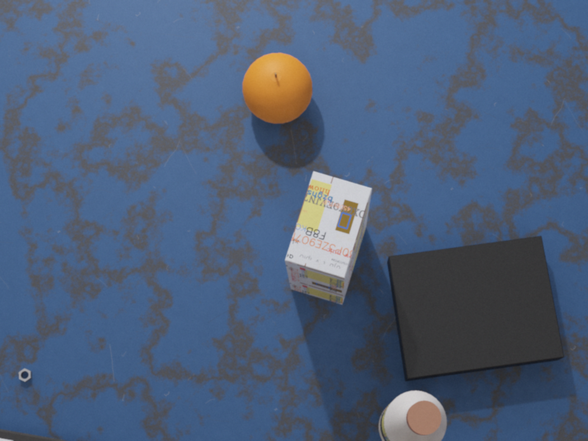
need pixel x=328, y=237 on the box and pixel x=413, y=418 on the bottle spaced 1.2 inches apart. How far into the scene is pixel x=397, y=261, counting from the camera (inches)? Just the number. 45.6
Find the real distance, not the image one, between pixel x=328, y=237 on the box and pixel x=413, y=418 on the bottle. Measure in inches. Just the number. 7.9
